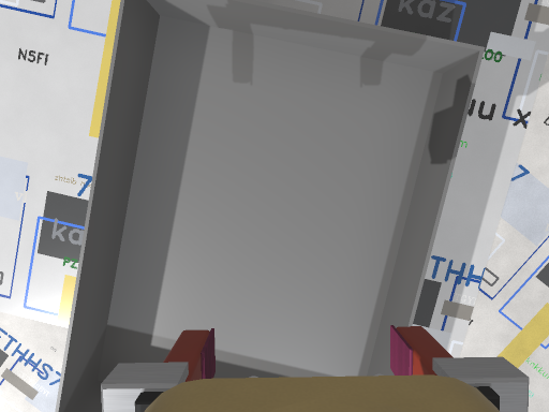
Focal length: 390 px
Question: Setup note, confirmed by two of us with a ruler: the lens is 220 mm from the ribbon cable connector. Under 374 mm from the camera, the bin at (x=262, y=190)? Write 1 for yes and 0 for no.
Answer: 1

